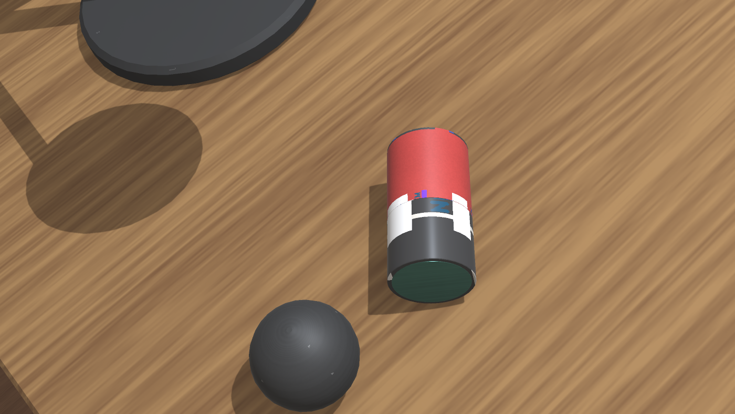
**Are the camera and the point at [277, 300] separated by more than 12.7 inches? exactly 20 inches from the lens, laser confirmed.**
Yes.

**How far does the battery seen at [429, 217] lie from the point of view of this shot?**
18.3 inches.

